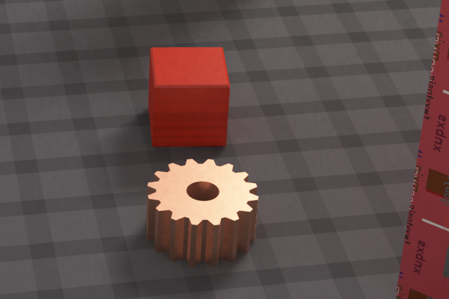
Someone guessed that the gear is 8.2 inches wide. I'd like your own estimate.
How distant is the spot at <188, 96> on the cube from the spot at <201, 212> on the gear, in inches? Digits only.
2.9

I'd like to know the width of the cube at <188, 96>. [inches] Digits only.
1.5

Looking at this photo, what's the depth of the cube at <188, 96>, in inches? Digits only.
26.5

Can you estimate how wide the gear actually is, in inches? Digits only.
1.7

